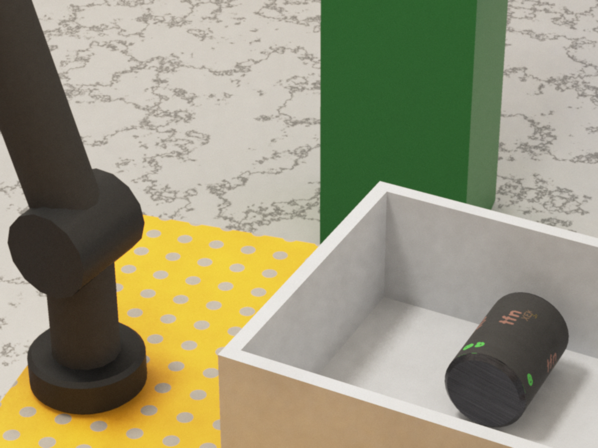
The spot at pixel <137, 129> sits 3.72 m from the camera.
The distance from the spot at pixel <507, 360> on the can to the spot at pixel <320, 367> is 0.18 m.
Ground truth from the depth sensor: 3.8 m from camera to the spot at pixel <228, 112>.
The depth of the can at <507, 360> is 1.54 m.
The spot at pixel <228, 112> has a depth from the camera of 3.8 m.
